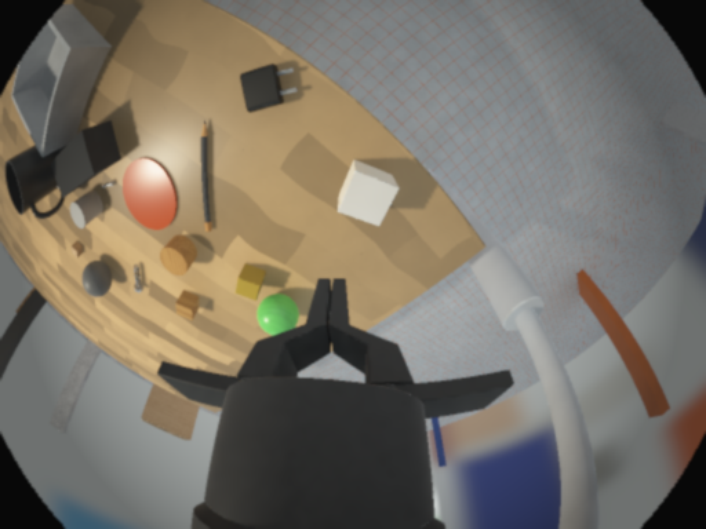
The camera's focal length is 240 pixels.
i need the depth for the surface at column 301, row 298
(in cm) 32.9 centimetres
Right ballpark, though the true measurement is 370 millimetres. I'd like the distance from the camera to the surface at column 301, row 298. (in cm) 37 centimetres
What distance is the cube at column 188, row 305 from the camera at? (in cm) 34.4 centimetres
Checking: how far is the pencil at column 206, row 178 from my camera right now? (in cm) 23.9 centimetres
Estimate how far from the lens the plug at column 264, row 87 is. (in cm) 17.6 centimetres
